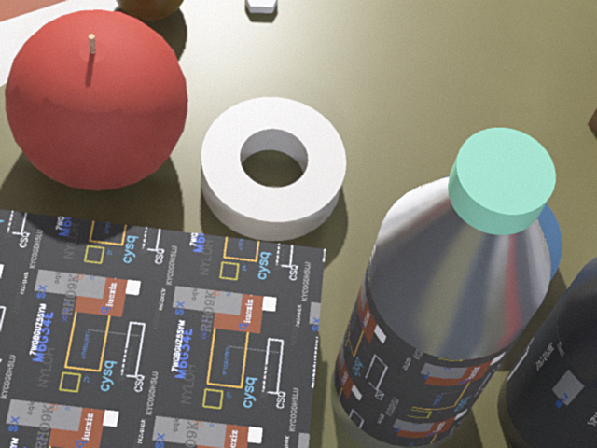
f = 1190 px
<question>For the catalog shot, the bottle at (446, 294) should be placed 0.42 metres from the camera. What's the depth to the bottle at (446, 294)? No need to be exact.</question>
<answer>0.38 metres</answer>
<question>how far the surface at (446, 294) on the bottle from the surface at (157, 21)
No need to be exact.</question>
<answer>0.28 metres</answer>
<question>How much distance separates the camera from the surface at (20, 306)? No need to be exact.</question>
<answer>0.49 metres</answer>
